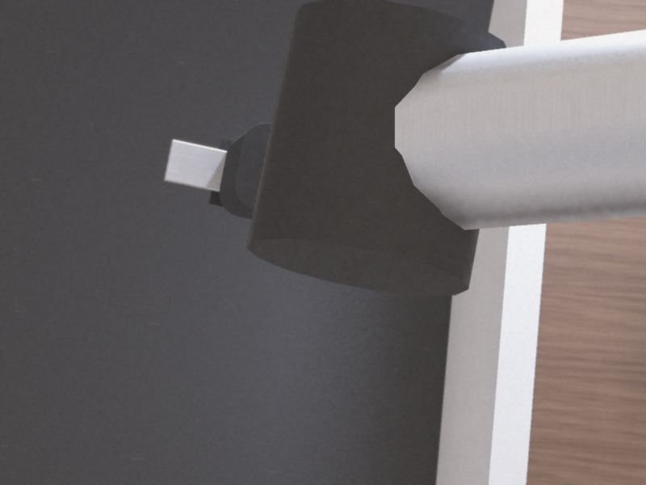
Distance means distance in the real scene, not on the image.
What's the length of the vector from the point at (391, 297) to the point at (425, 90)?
155.2 centimetres
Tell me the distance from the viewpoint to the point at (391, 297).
231 centimetres
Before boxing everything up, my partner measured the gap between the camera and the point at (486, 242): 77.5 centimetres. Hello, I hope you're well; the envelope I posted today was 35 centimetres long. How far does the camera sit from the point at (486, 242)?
77.5 centimetres
